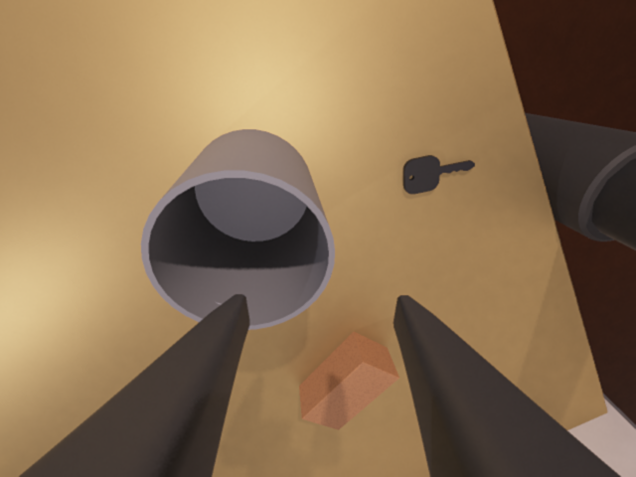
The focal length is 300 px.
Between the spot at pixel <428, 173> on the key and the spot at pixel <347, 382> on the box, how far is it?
20.2 cm
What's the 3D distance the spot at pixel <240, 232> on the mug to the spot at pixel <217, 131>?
7.4 cm
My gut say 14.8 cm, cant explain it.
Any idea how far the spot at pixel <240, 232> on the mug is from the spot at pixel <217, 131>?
7.4 cm
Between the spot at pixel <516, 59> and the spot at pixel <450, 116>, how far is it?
80.7 cm
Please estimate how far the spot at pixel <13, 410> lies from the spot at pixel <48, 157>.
28 cm
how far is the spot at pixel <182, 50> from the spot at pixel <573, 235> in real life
138.2 cm
